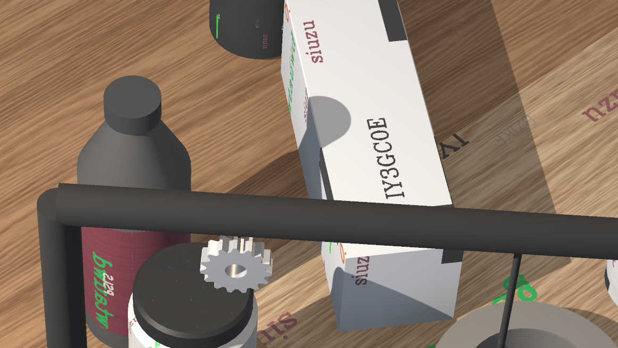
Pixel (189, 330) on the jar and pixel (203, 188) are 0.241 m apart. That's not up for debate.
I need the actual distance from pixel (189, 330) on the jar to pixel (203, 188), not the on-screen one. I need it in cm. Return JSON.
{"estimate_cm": 24.1}

